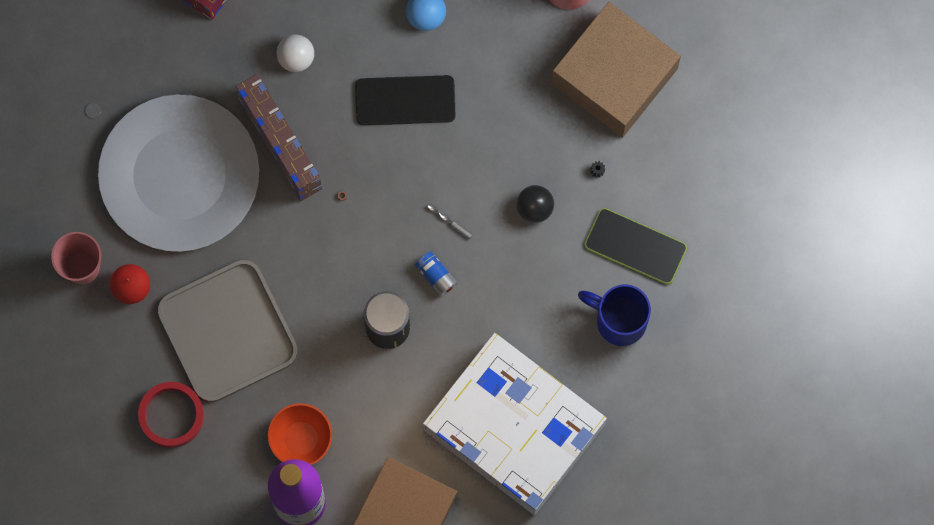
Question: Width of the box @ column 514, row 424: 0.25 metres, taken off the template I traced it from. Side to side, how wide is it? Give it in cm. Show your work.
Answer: Physical size ≈ 25.0 cm (given)
Answer: 25.0 cm
